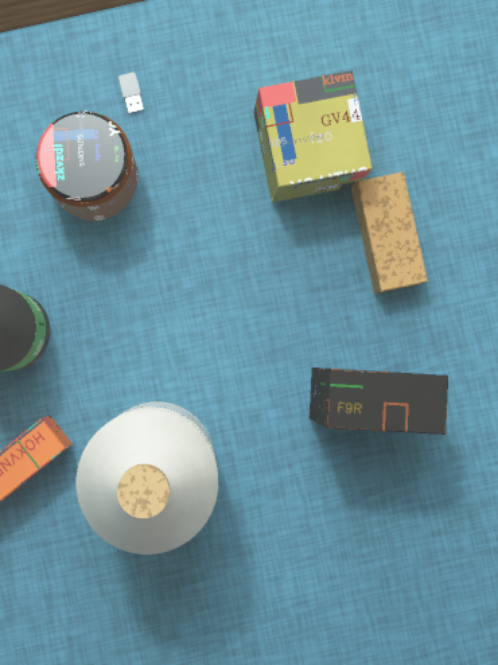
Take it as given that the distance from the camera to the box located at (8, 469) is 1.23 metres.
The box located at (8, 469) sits 1.23 metres from the camera.
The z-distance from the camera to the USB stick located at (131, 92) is 1.3 metres.
